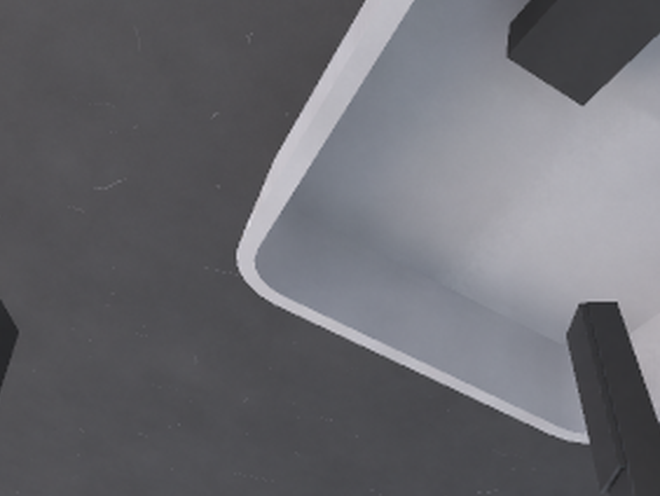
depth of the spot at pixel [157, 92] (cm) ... 23.2
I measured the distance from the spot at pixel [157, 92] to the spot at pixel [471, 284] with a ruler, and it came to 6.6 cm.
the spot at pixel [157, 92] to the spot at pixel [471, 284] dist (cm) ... 6.6
